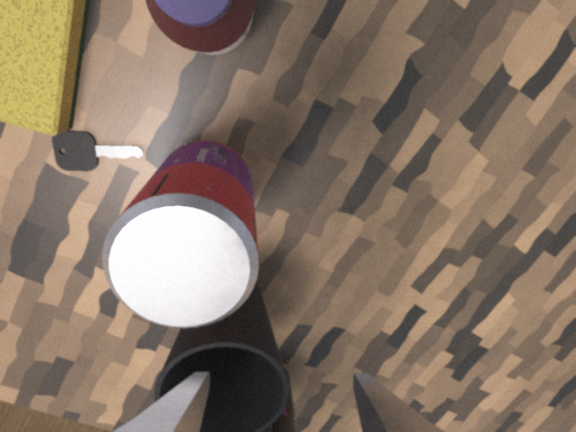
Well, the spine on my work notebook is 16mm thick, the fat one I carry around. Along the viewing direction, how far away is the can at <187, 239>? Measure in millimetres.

155

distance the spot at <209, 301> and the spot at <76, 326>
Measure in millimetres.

200

